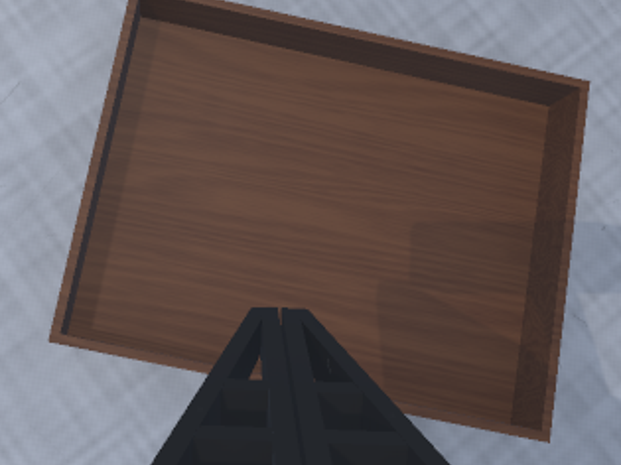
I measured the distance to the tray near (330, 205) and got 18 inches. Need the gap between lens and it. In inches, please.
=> 18
